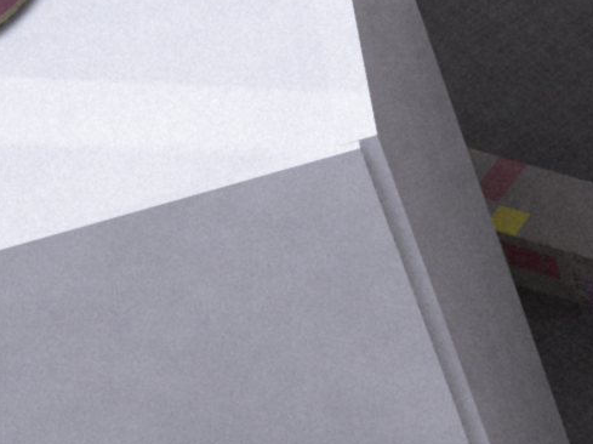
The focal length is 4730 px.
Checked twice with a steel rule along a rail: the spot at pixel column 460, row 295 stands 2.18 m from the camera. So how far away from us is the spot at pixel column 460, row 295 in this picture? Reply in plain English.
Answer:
The distance between the lens and the spot at pixel column 460, row 295 is 2.18 m.
